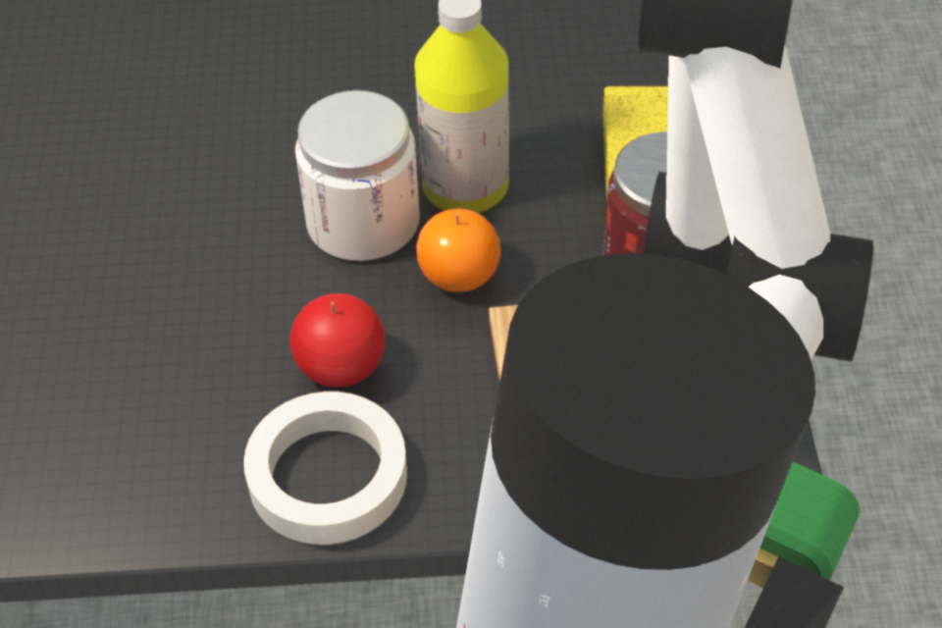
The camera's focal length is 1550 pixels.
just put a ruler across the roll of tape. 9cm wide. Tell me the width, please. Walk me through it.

Real span = 9.0 cm (your figure)
There's nothing to calculate: the width is 9.0 cm.
